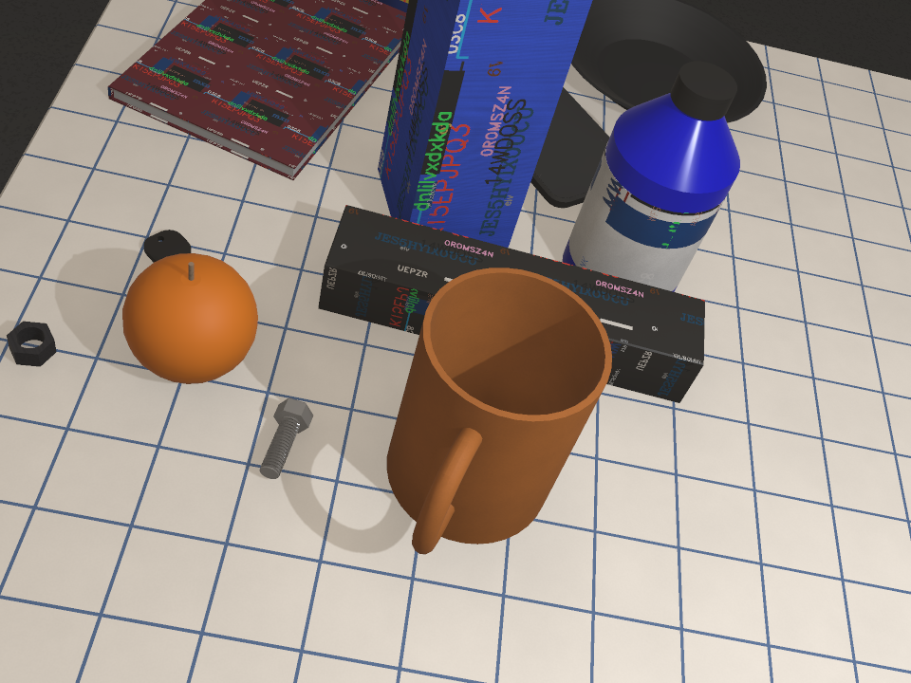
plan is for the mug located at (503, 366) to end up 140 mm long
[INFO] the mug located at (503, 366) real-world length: 131 mm
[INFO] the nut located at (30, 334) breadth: 20 mm
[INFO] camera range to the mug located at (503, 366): 516 mm
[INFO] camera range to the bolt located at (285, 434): 499 mm
